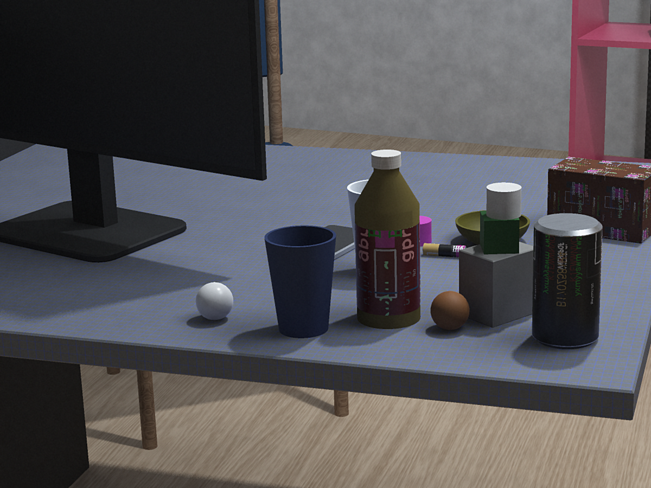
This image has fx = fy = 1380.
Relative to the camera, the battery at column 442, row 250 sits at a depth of 1.63 metres.
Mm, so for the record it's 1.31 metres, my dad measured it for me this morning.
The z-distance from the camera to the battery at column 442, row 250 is 1.31 metres.
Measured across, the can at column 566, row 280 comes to 0.05 metres.
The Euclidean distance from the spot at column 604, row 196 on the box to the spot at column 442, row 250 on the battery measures 0.17 metres.
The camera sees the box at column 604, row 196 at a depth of 1.34 metres.
